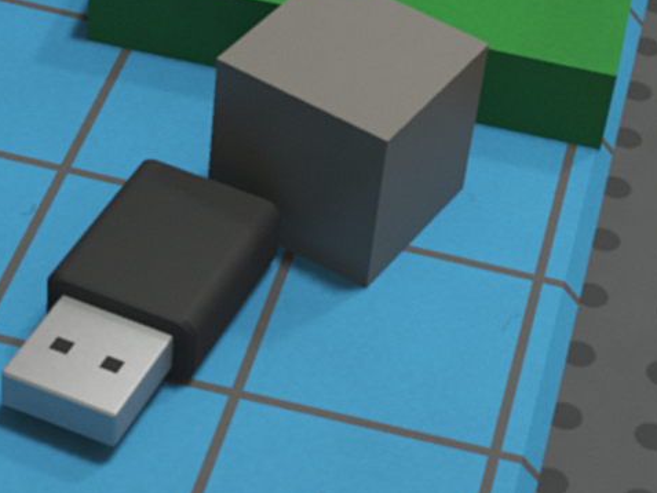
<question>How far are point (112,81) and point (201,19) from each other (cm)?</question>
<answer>1.2</answer>
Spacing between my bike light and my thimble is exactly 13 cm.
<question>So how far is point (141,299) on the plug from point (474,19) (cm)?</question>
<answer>5.8</answer>
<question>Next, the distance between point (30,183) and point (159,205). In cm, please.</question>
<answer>2</answer>
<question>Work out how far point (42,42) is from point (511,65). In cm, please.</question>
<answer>5.4</answer>
